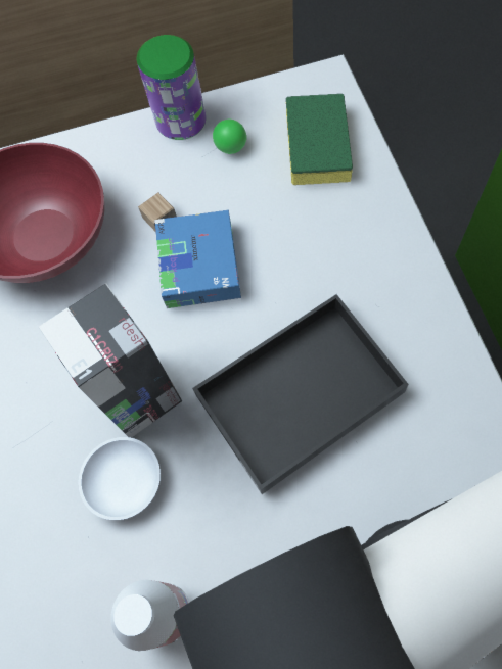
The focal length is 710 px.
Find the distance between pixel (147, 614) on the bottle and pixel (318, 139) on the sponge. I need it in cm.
56.2 cm
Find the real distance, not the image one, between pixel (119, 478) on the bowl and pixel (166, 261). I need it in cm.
24 cm
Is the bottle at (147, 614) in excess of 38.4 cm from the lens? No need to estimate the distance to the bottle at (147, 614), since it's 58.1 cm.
yes
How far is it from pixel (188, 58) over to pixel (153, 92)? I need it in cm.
5.8 cm
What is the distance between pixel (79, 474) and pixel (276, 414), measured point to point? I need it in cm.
21 cm
